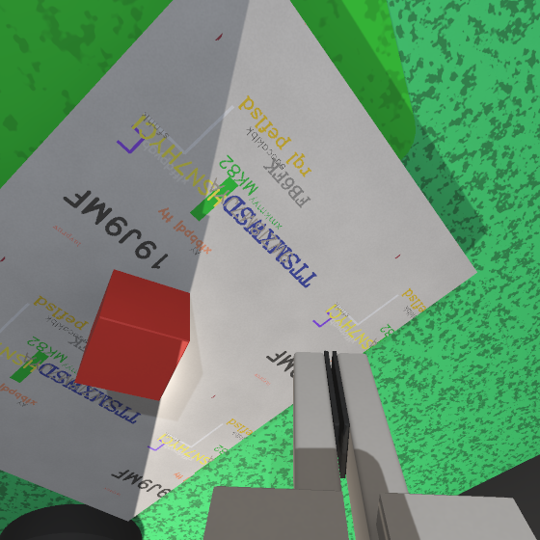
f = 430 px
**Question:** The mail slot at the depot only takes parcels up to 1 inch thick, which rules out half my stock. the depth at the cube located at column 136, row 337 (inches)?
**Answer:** 6.1

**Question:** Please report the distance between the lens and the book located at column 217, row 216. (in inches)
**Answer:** 6.7

